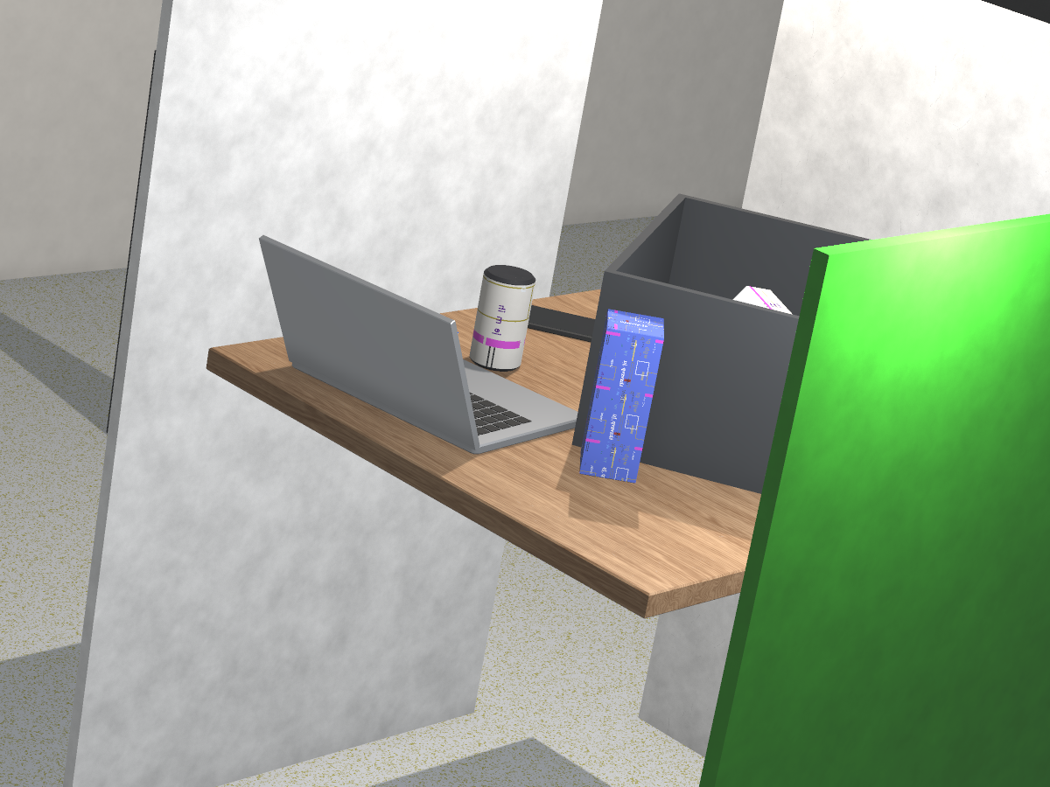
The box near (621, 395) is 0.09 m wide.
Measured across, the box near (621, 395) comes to 0.09 m.
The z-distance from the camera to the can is 4.68 m.
